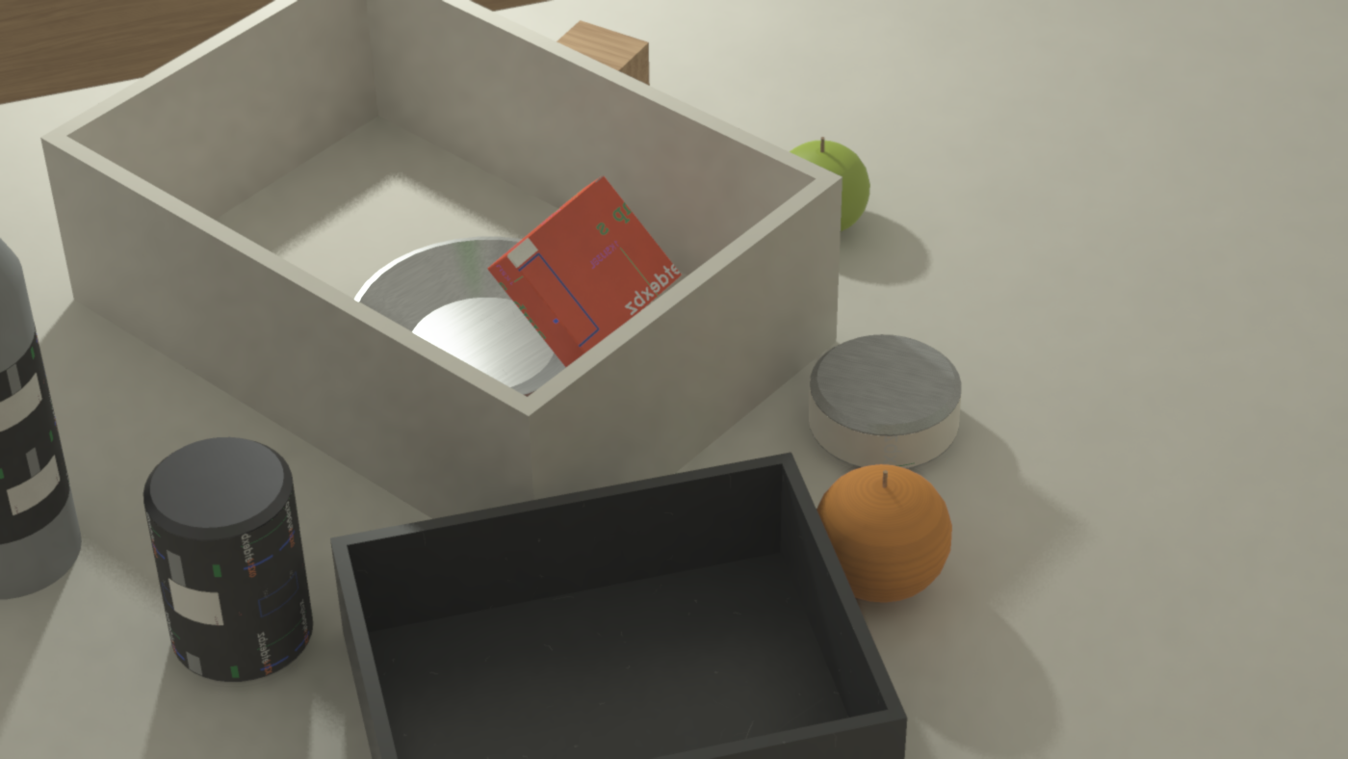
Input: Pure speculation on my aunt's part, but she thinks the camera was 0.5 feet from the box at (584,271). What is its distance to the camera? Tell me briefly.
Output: The box at (584,271) has a depth from the camera of 4.9 feet.
